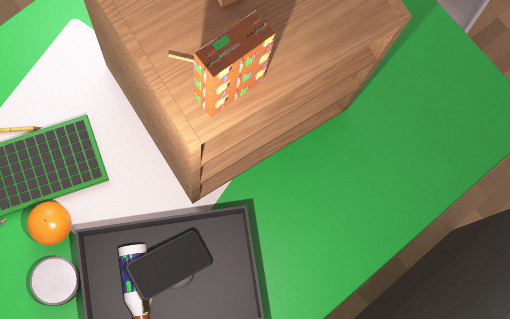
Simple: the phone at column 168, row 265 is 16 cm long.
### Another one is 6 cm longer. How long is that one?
22 cm

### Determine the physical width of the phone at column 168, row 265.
7.8 cm

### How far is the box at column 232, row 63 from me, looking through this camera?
98.8 cm

